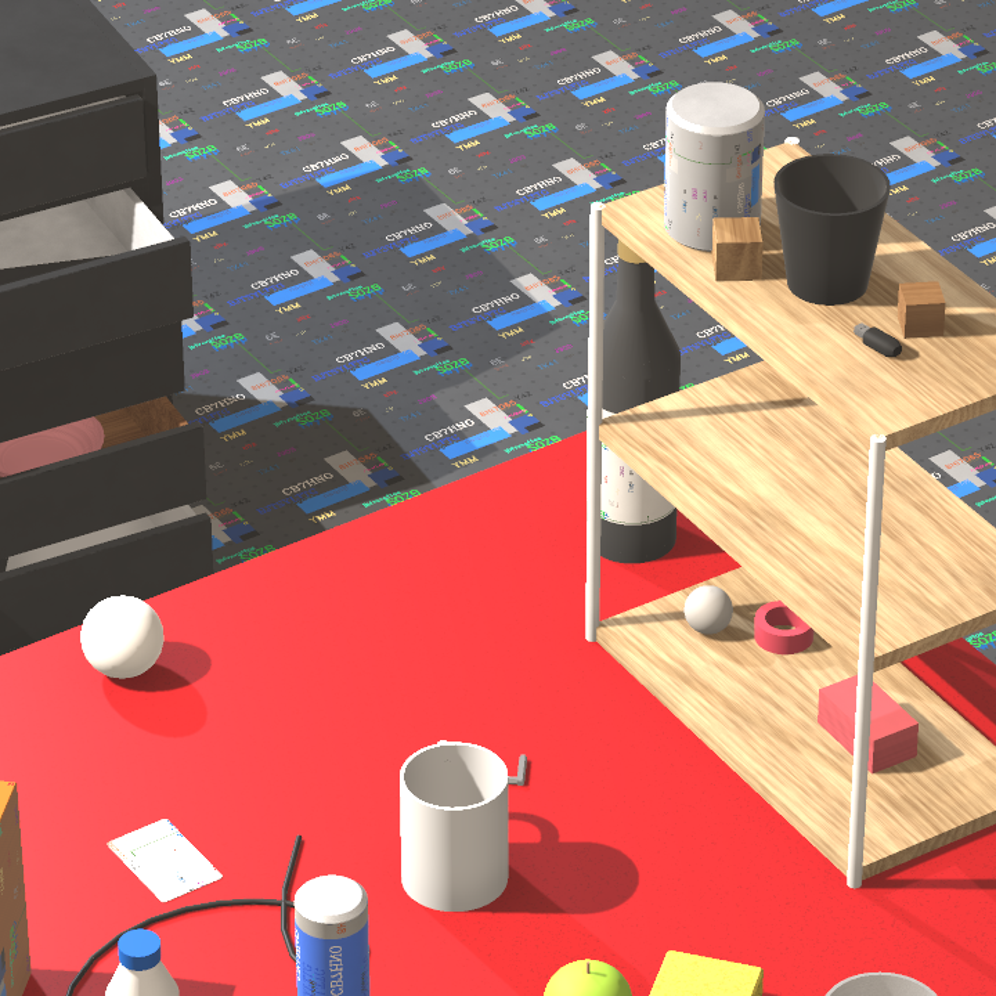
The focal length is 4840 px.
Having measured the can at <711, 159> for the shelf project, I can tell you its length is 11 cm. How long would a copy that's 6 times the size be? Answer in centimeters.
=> 66
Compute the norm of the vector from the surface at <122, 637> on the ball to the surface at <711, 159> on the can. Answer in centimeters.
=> 56
